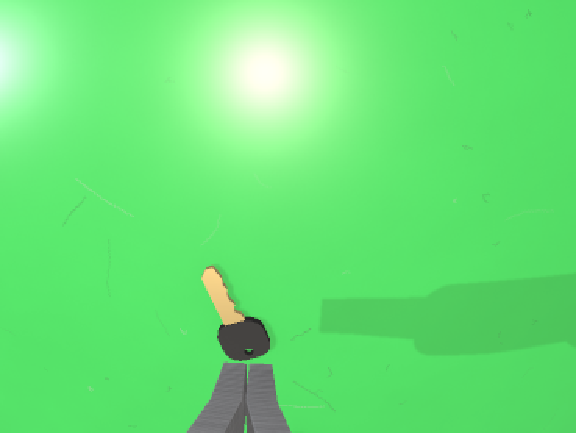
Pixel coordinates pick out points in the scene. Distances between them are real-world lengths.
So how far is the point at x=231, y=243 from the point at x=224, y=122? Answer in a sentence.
I get 45 mm.
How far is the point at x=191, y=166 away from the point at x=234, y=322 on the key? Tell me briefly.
Approximately 66 mm.
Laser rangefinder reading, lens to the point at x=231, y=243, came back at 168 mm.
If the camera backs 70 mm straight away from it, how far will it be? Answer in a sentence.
It works out to 238 mm.
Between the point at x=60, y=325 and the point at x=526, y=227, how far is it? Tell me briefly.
203 mm
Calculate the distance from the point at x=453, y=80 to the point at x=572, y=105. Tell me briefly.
Straight line: 54 mm.
